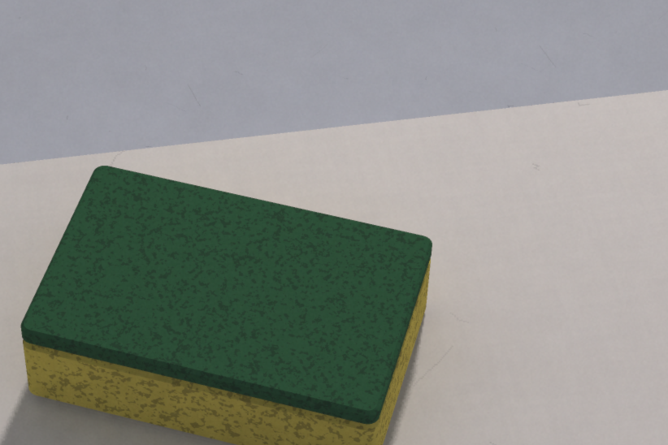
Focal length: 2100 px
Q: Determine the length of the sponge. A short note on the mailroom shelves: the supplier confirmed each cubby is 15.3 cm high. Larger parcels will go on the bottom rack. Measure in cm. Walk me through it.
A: Depth ≈ 60.6 cm
Edge pixels: (46, 270), (409, 359)
Size in pixels = sqrt((409 - 46)^2 + (359 - 270)^2) = 374 px
True size = depth * size in pixels / focal length = 60.6 * 374 / 2100 = 10.8 cm
